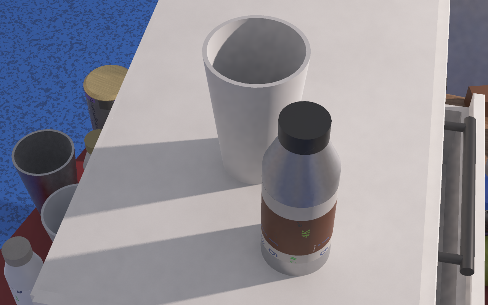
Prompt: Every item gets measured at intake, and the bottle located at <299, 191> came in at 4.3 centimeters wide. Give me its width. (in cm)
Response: 4.3 centimeters

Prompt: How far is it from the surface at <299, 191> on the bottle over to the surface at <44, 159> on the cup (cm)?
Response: 57 centimeters

